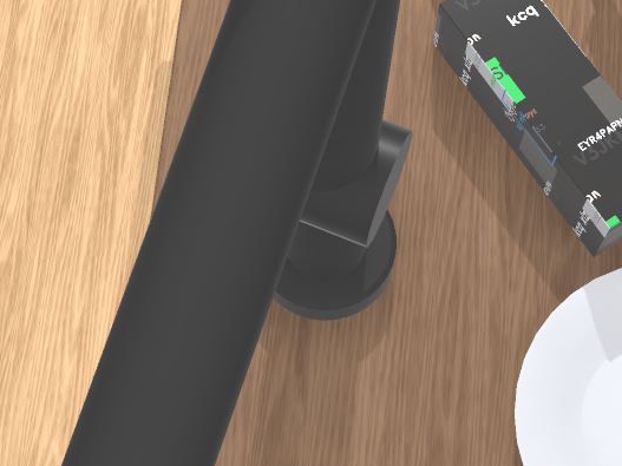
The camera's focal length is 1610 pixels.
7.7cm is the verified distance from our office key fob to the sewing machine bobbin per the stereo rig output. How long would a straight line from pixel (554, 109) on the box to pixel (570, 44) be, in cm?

Around 5.3 cm.

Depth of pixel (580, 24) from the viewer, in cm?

I'd say 125.2 cm.

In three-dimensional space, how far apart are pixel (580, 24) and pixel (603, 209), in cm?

Somewhere around 19 cm.

